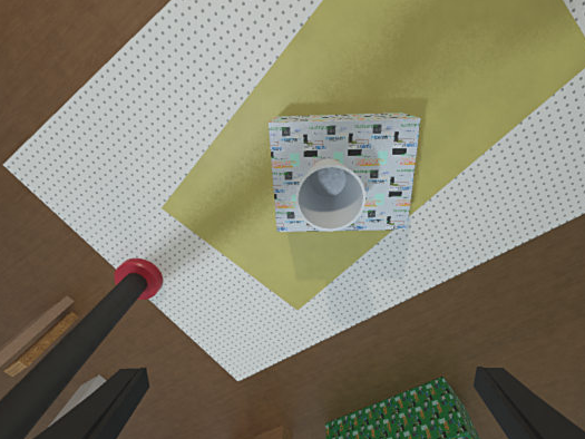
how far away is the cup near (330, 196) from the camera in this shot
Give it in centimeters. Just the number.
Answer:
43.8
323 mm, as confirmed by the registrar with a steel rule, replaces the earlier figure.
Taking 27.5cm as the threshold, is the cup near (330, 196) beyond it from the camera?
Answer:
Yes
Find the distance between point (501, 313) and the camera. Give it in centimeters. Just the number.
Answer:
118.5
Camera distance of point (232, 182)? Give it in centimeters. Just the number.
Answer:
40.2
